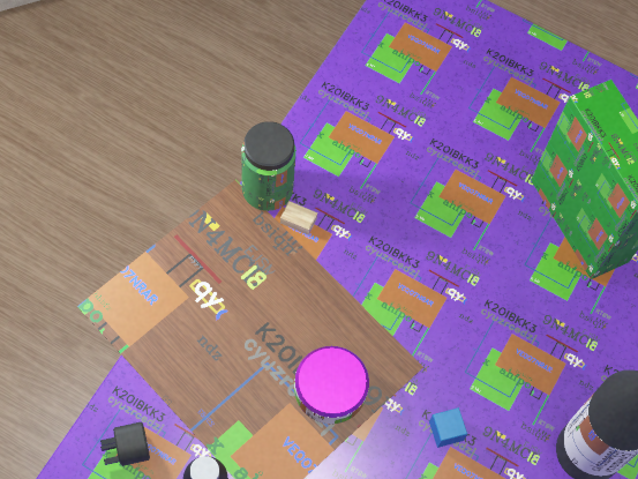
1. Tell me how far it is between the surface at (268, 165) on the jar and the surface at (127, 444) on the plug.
roughly 0.35m
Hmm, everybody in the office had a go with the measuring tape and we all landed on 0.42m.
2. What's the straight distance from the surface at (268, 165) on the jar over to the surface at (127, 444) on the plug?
0.42m
